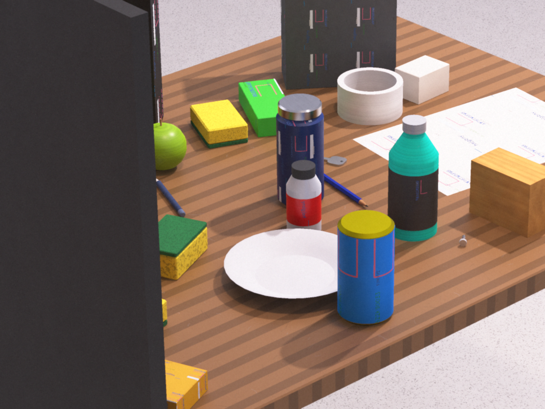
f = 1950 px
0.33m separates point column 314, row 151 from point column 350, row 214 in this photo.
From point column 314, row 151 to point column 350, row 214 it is 0.33m.
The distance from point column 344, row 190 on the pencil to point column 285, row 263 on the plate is 0.27m.
